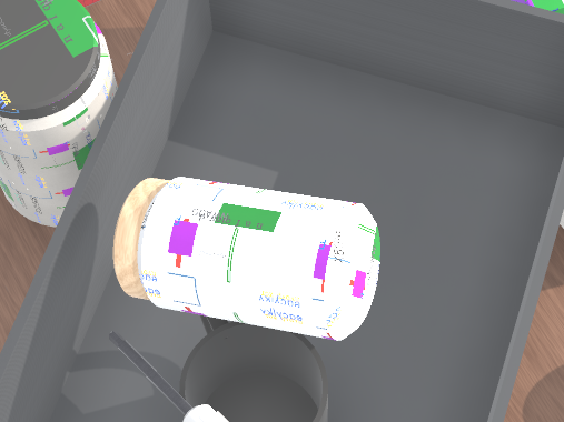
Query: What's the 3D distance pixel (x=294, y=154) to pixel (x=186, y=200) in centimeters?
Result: About 17.9cm
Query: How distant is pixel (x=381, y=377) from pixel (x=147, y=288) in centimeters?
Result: About 17.2cm
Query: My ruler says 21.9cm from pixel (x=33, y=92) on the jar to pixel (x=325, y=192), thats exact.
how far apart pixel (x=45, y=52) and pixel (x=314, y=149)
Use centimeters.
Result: About 21.1cm
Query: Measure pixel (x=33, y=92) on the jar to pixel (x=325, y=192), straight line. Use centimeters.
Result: 21.9cm
